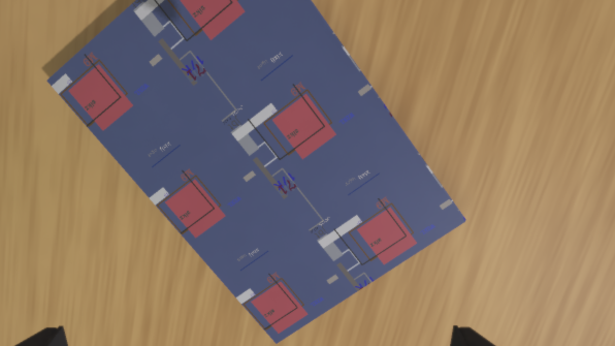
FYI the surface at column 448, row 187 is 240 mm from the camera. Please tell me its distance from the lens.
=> 240 mm
